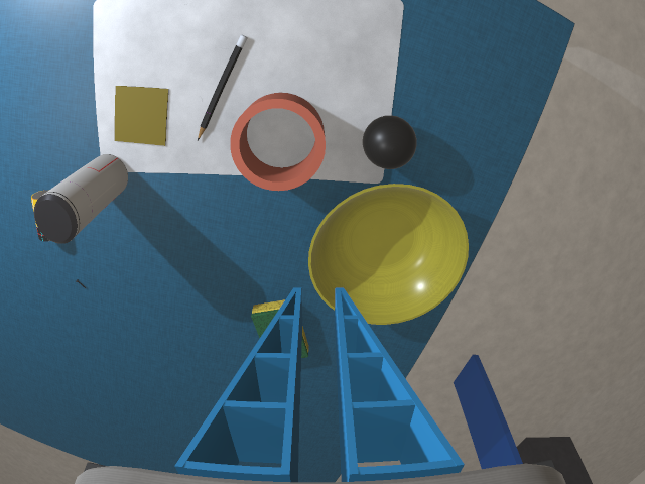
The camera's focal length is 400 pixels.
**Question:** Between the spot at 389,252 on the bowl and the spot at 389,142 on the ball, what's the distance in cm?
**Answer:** ~16.2 centimeters

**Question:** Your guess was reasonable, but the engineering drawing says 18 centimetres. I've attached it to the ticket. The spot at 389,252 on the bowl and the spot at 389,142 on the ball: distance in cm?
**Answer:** 18 centimeters

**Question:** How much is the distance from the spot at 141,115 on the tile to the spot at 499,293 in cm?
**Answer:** ~172.1 centimeters

